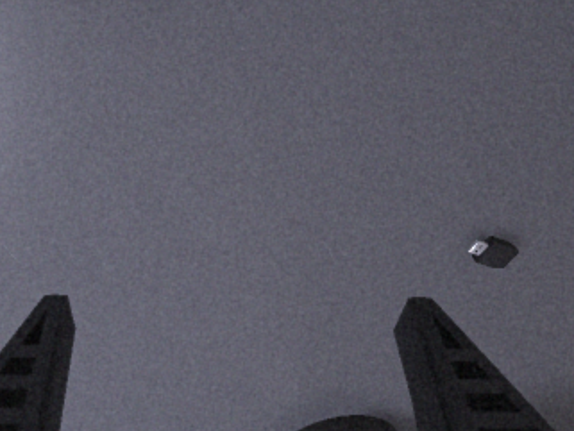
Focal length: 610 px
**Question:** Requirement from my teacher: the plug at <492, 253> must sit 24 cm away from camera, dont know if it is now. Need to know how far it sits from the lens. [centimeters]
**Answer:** 32.6

